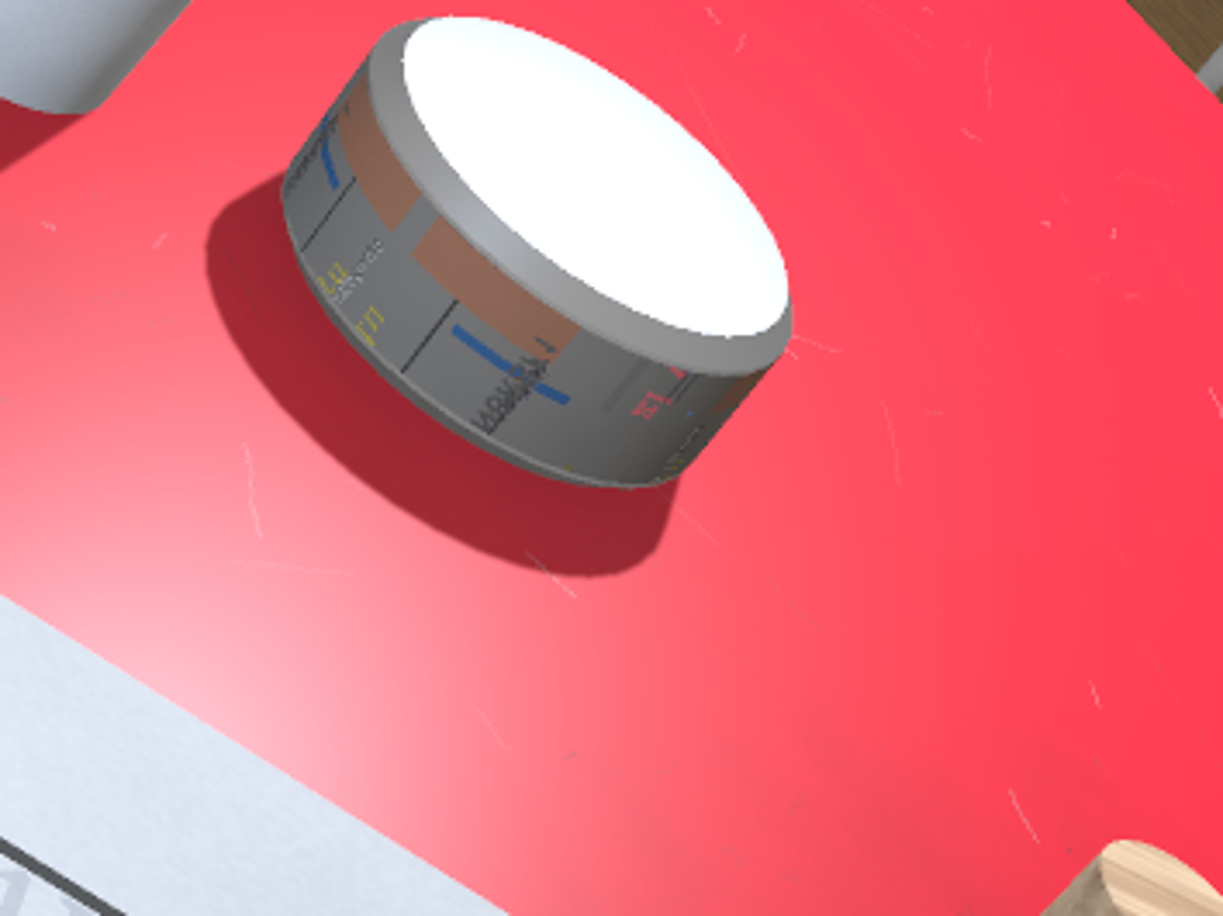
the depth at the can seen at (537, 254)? 0.699 metres from the camera.
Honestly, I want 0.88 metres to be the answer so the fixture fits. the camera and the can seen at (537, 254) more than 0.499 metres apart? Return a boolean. True
